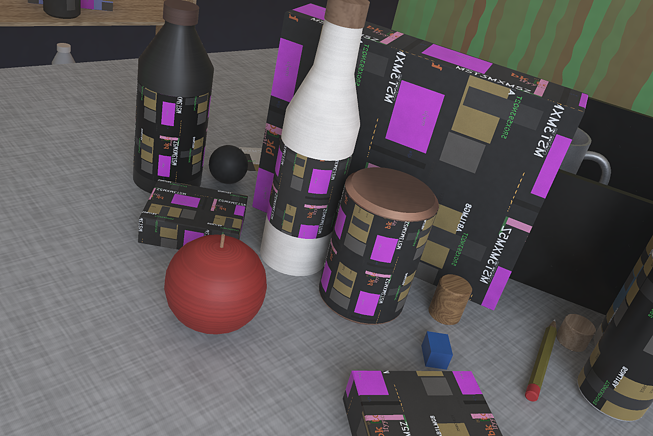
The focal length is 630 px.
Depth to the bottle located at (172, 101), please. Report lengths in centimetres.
55.5 cm

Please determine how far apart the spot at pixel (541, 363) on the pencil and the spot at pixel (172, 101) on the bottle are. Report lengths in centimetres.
38.1 cm

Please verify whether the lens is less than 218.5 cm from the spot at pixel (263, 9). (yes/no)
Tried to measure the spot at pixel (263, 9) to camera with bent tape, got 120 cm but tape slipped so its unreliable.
no

